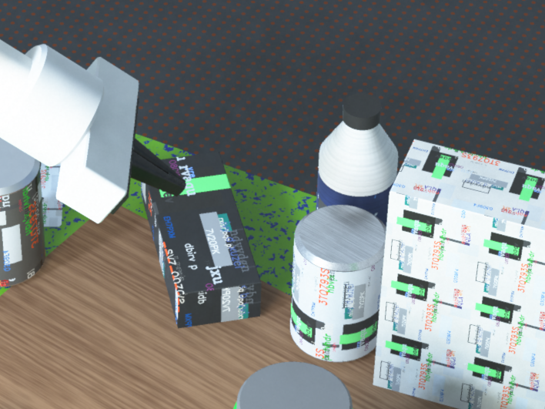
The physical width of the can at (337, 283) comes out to 0.07m.
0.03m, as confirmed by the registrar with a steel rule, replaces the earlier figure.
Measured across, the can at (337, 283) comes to 0.03m.
